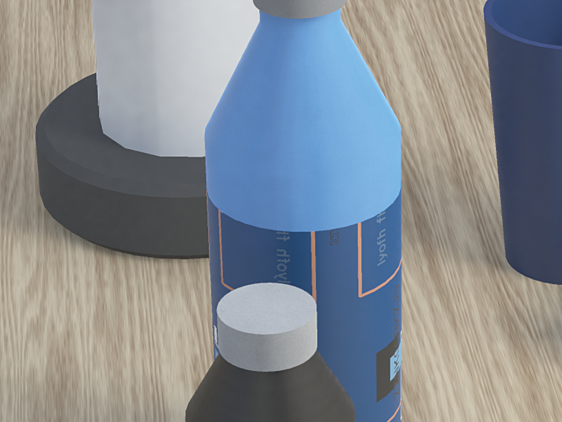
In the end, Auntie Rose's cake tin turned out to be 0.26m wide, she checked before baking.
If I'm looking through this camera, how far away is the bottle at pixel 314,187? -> The depth of the bottle at pixel 314,187 is 0.782m.
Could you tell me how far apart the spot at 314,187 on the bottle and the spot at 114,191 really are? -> The spot at 314,187 on the bottle and the spot at 114,191 are 0.233m apart.
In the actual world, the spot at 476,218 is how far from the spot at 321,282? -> The segment joining the spot at 476,218 and the spot at 321,282 has a length of 0.249m.
